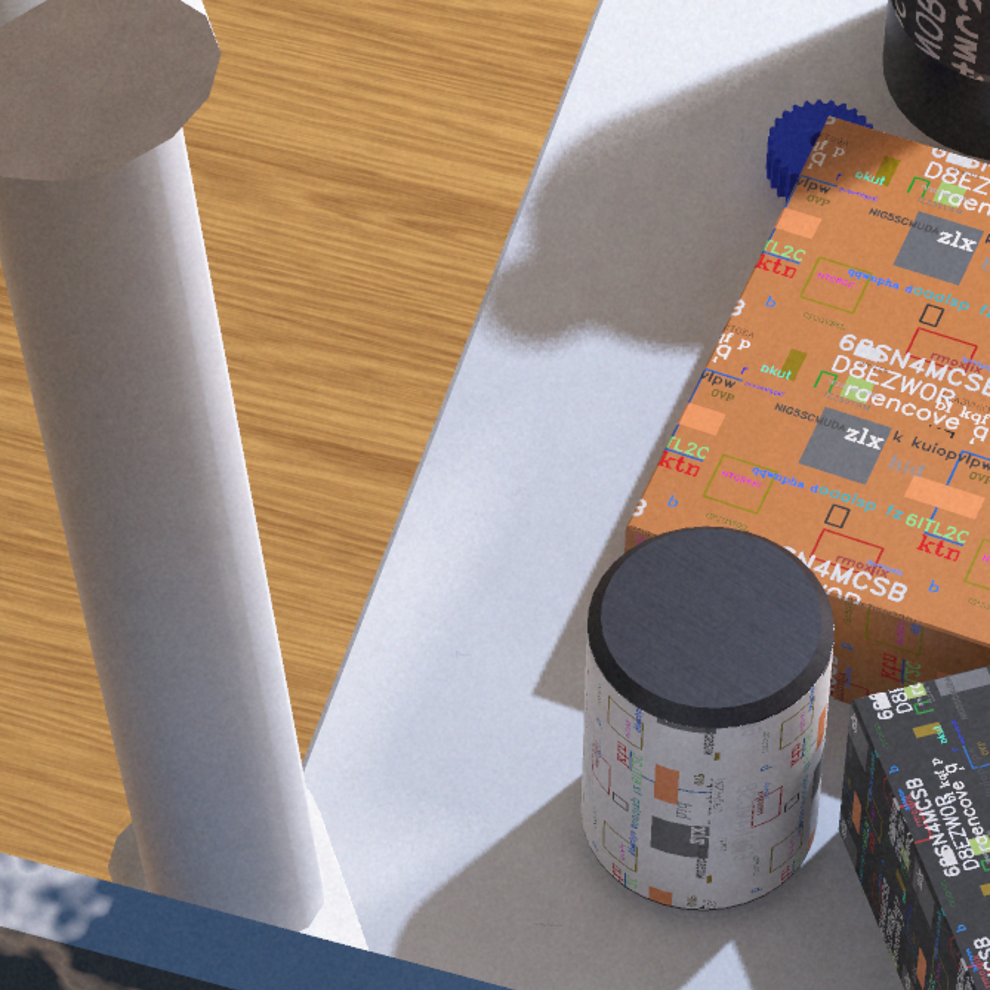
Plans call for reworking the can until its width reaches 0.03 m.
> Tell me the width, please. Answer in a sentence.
The physical width of the can comes out to 0.07 m.
